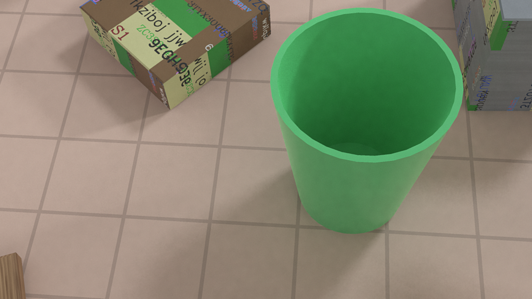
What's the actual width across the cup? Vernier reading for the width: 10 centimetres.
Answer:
10 centimetres.
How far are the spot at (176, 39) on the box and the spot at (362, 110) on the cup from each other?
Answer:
14.9 centimetres.
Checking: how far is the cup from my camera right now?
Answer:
45.9 centimetres.
